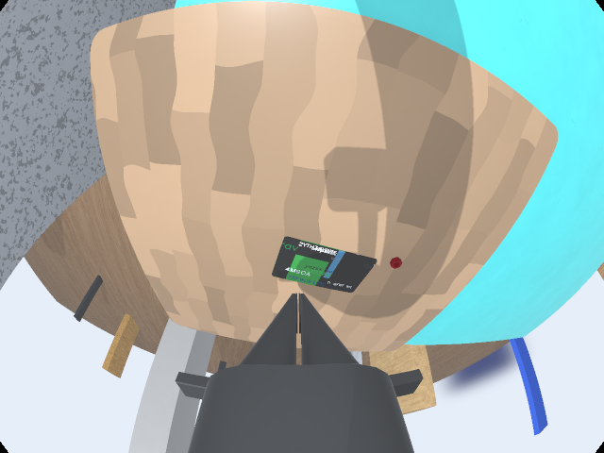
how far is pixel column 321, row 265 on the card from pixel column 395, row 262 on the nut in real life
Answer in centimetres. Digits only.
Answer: 6.7
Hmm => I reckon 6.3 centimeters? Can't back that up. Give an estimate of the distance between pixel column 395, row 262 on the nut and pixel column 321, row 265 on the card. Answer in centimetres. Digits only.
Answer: 6.7
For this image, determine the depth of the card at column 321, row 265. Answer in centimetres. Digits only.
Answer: 20.4
